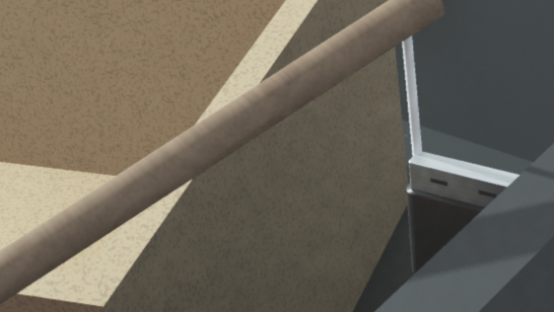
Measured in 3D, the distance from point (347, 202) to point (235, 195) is 138 millimeters.
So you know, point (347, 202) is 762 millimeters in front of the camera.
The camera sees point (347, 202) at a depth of 762 millimeters.
